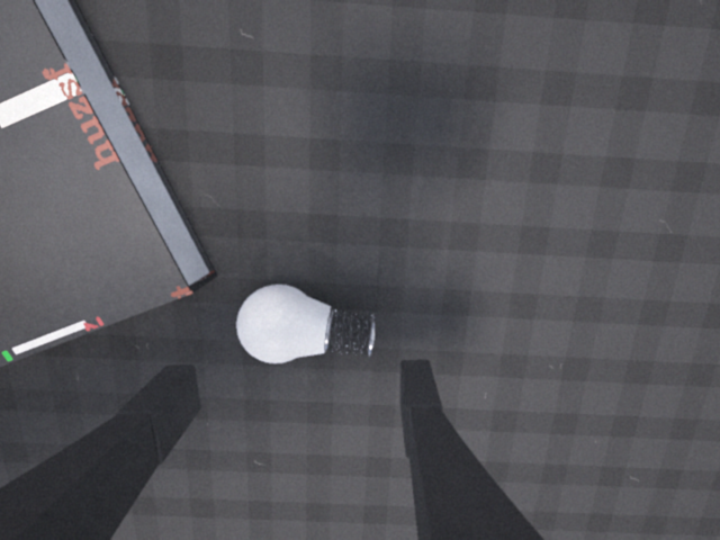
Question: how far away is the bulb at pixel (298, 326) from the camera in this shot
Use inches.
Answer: 5.2

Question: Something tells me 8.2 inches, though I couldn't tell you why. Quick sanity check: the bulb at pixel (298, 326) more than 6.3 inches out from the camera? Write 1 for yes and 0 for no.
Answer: 0

